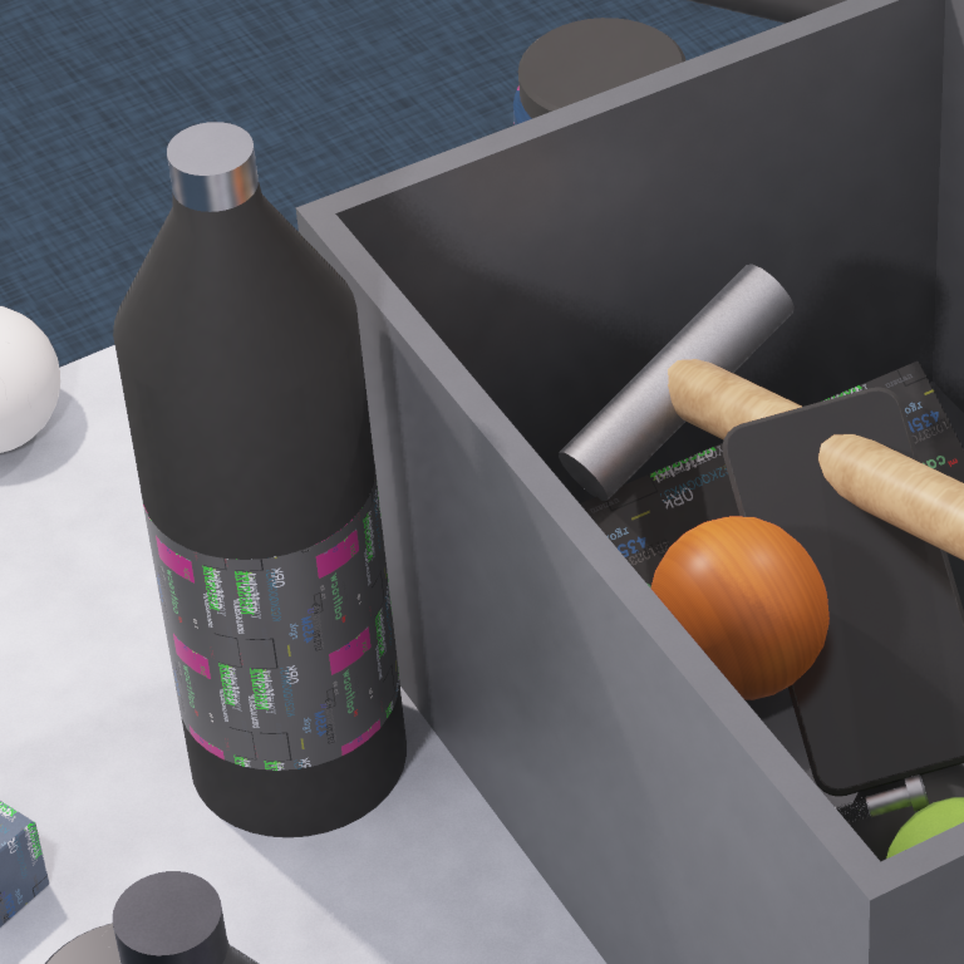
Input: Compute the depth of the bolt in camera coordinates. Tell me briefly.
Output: Depth: 1.26 metres.
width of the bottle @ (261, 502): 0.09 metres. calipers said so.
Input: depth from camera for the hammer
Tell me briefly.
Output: 1.35 metres.
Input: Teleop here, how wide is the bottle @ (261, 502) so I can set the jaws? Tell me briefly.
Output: It's 0.09 metres.
